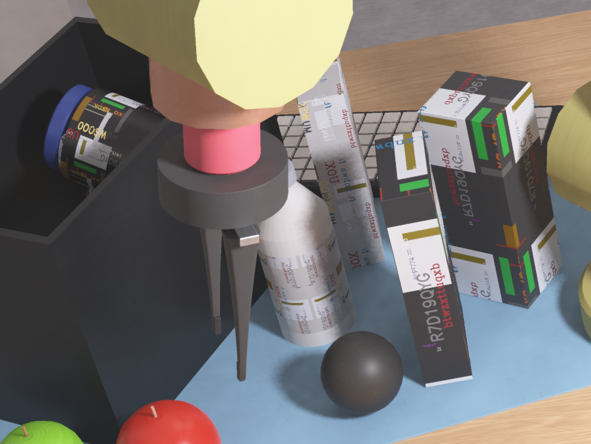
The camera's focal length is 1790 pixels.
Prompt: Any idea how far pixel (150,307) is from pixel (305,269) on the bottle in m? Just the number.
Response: 0.13

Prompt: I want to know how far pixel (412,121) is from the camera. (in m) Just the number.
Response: 1.76

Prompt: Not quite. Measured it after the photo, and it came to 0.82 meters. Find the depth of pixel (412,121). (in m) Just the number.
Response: 0.82

